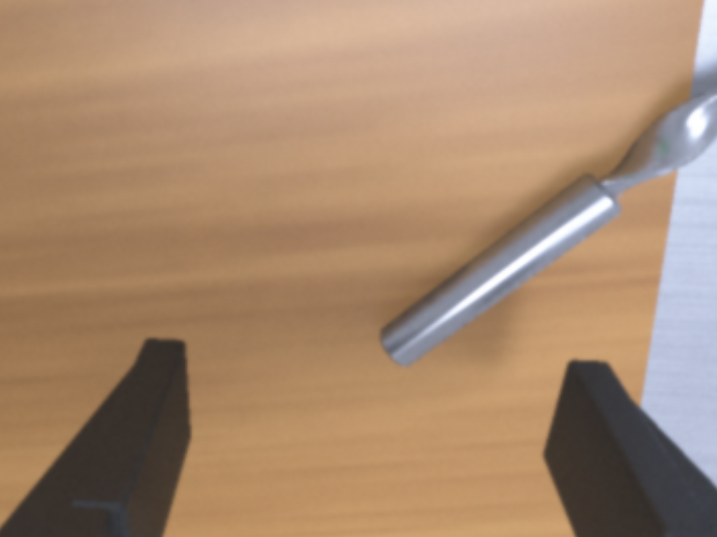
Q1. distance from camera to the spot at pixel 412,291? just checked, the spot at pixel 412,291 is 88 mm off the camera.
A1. 88 mm

